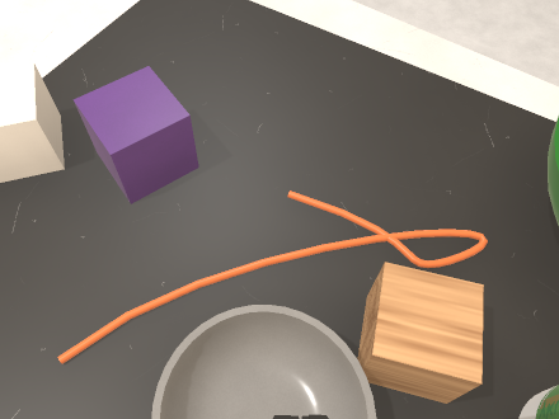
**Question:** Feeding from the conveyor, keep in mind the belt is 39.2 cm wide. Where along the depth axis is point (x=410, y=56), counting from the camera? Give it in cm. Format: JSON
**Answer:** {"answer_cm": 31.7}

